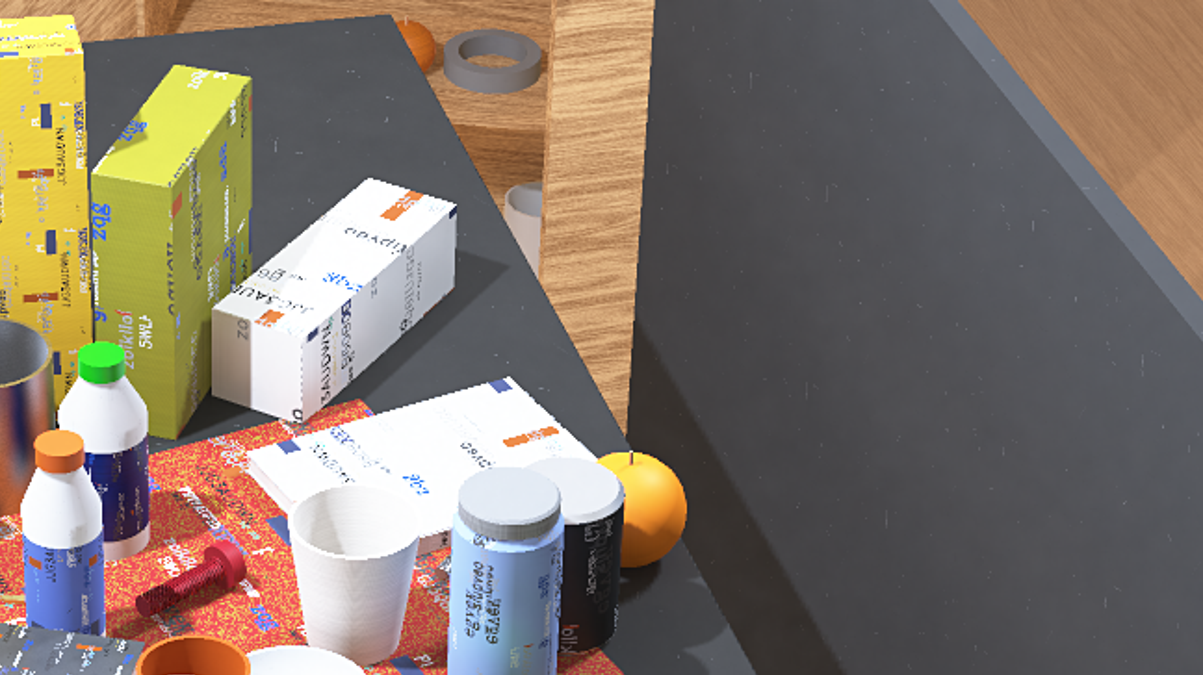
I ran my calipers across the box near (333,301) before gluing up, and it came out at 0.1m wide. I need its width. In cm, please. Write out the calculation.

Physical size ≈ 10.0 cm (given)
So the width is 10.0 cm.
